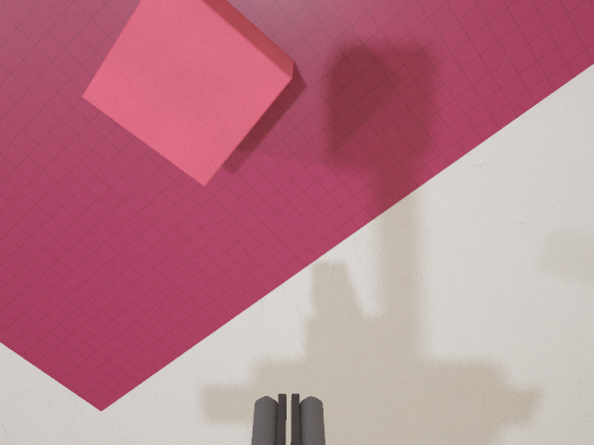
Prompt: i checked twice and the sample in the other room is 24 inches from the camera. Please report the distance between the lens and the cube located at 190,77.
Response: roughly 6 inches

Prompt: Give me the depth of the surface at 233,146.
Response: roughly 6 inches

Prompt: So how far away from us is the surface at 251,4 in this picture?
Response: roughly 7 inches

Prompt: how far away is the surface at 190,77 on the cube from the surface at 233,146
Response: roughly 1 inch

